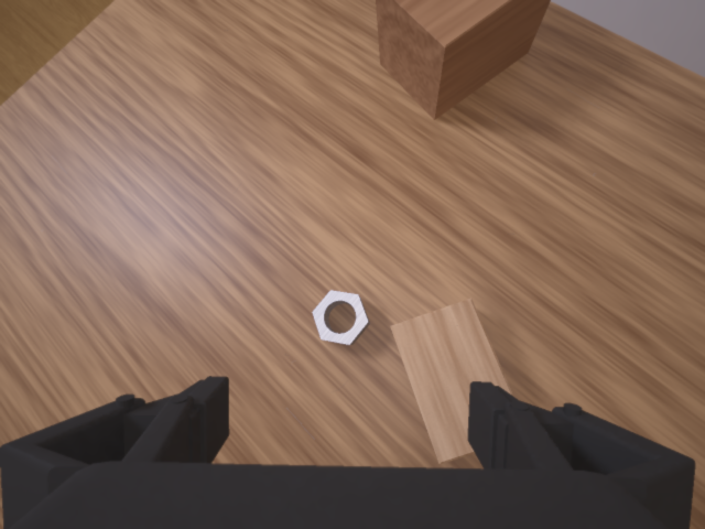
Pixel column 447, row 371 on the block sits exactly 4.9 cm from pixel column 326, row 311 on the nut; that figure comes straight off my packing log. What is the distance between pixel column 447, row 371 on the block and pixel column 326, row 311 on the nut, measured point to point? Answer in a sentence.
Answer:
The vector from pixel column 447, row 371 on the block to pixel column 326, row 311 on the nut has a length of 4.9 cm.
